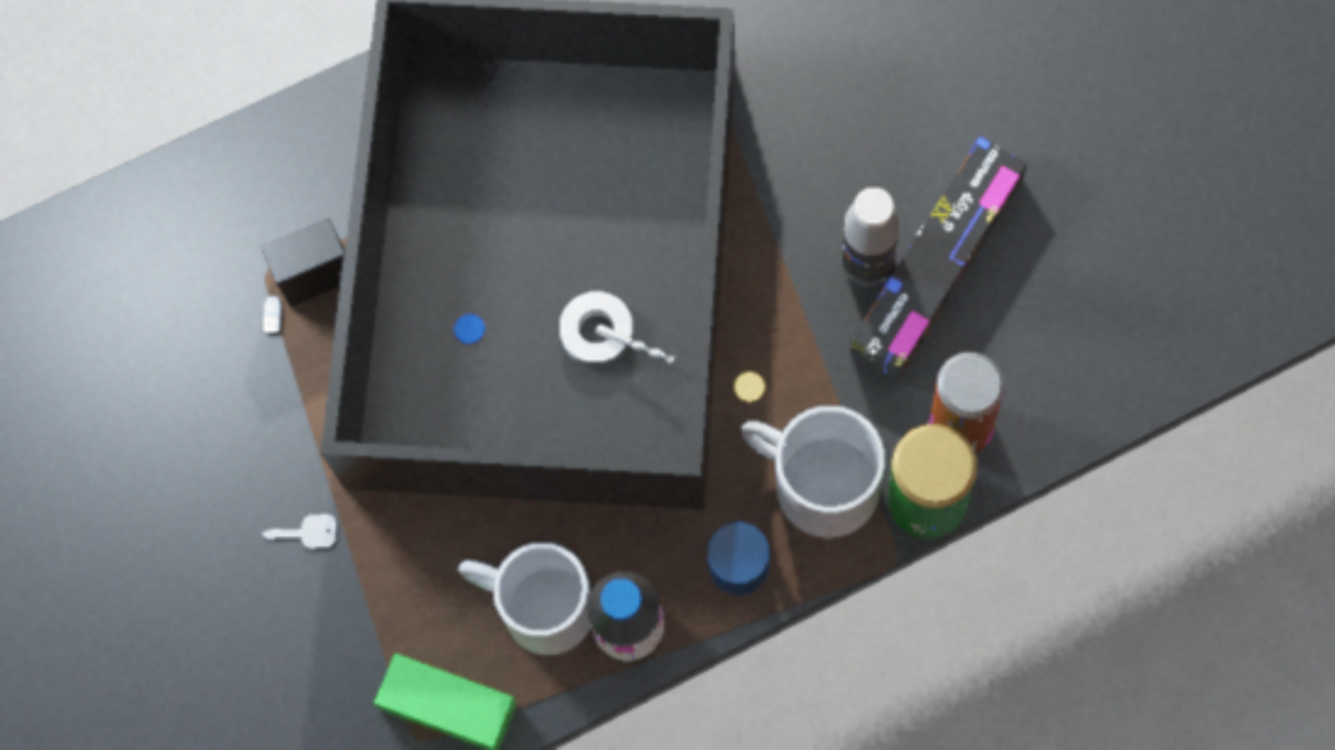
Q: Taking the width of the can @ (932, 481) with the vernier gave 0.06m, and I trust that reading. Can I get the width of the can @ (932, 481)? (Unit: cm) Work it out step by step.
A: True size ~ 6.0 cm (your figure)
So the width is 6.0 cm.
